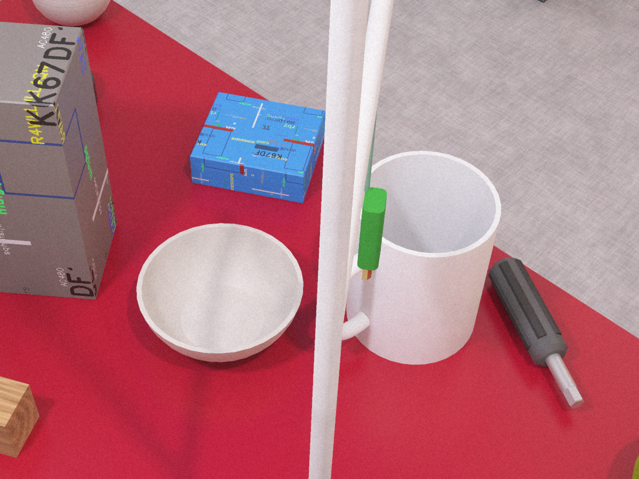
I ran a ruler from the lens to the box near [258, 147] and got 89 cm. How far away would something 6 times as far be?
534 cm
